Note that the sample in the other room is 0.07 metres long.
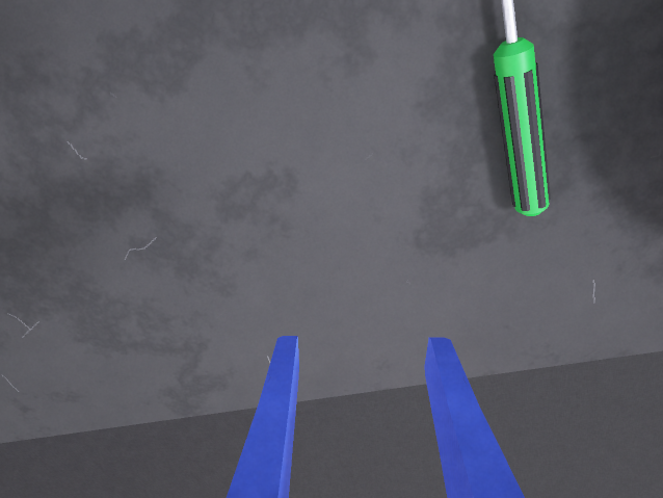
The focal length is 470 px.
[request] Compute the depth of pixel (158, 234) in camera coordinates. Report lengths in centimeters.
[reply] approximately 22 cm
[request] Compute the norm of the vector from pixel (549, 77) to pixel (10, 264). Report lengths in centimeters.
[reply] approximately 25.5 cm
